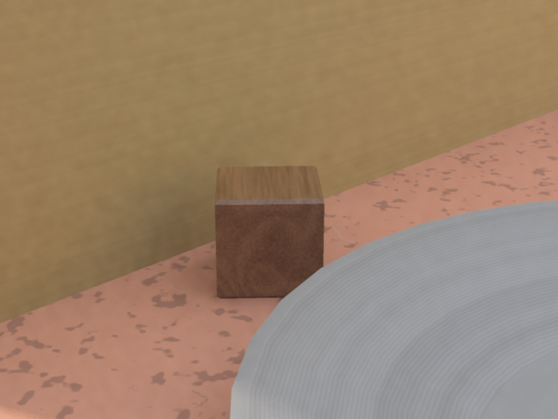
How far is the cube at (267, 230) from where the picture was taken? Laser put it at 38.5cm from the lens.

38.5cm

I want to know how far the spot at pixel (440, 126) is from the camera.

55.6cm

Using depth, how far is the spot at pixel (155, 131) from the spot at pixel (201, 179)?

3.6cm

